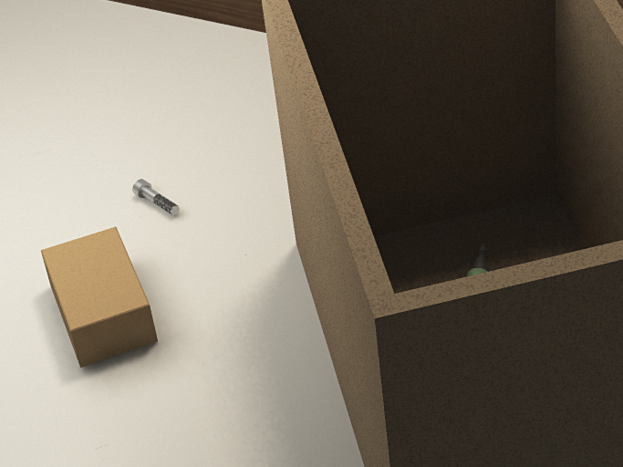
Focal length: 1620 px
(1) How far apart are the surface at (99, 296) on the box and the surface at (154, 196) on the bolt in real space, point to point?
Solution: about 0.128 meters
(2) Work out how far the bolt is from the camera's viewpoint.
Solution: about 1.156 meters
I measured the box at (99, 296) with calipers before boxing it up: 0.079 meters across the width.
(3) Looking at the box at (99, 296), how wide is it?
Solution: 0.079 meters
